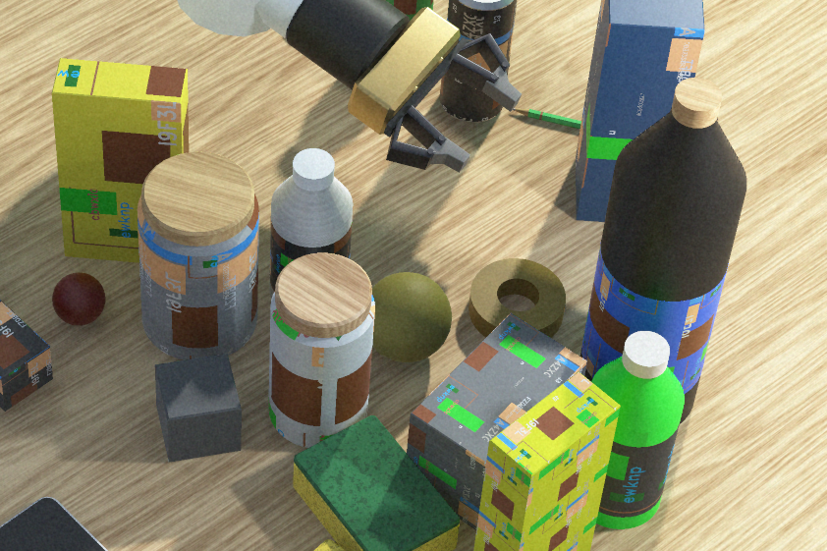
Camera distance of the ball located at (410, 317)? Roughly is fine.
1.7 m.
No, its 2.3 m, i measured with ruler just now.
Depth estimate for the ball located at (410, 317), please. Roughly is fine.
2.3 m.
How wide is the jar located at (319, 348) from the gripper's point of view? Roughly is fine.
0.1 m.
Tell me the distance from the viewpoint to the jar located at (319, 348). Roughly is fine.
2.2 m.
